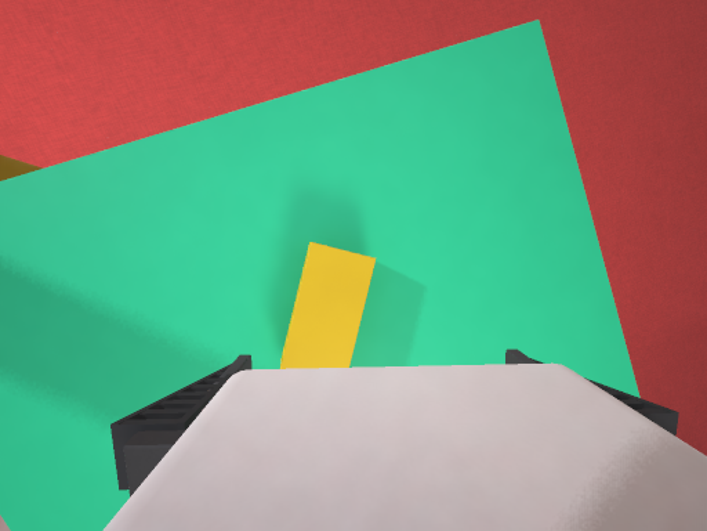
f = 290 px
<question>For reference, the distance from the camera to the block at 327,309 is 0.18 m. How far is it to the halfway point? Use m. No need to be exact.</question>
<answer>0.09 m</answer>
